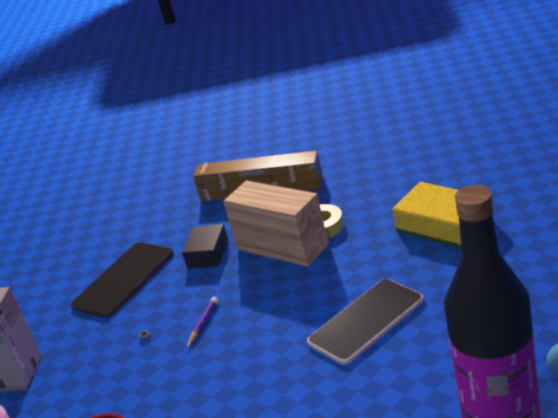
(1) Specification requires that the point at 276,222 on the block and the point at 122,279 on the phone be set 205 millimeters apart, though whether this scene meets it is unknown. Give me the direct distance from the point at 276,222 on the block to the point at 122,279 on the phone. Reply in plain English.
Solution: Just about 244 millimeters.
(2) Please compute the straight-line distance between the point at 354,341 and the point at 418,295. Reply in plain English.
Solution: That's roughly 107 millimeters.
